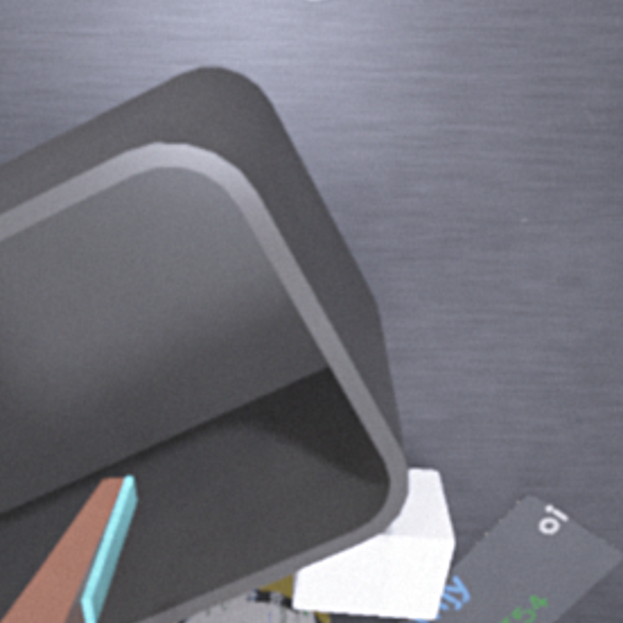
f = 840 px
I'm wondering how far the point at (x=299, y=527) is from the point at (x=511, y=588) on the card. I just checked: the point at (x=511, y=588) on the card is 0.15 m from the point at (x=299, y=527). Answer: 0.15 m
